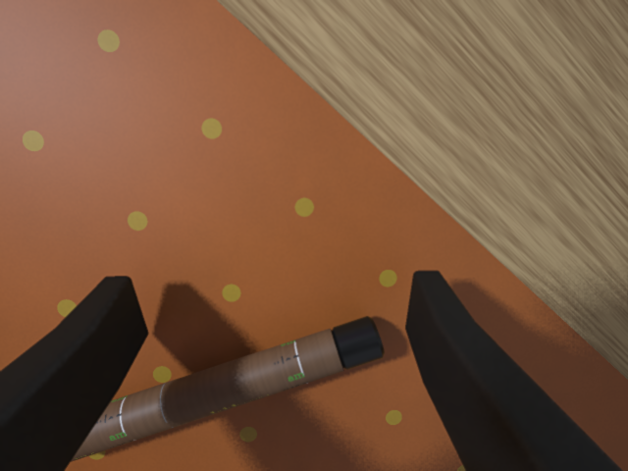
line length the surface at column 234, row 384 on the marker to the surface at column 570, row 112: 12.1 cm
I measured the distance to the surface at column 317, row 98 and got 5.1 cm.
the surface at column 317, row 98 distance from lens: 5.1 cm
